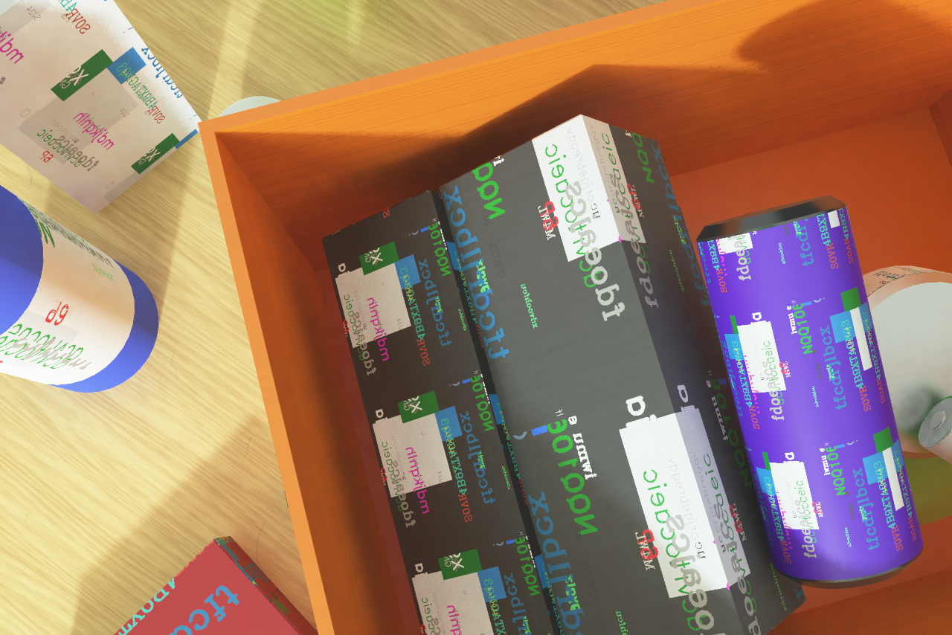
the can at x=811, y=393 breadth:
52 millimetres
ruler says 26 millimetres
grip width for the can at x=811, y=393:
26 millimetres
